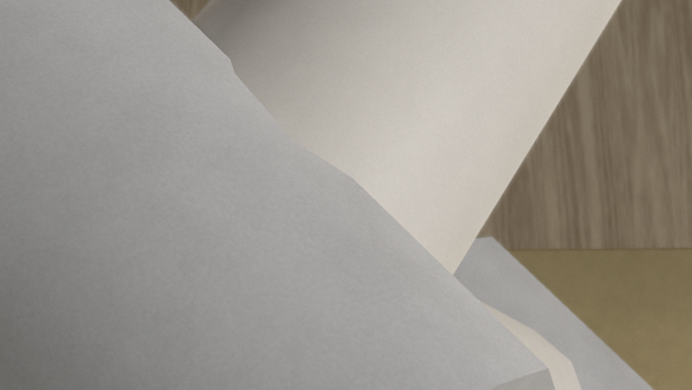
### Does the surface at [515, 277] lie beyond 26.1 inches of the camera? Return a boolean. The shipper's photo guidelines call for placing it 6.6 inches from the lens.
false

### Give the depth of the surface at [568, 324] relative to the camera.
Maybe 21.6 inches.

